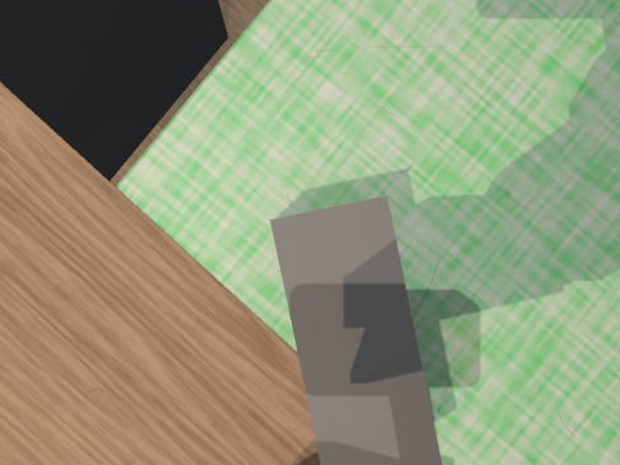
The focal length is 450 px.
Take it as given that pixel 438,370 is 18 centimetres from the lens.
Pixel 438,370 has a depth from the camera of 18 centimetres.
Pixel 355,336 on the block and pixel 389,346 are 1.1 centimetres apart.
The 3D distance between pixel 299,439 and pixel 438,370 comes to 6.1 centimetres.
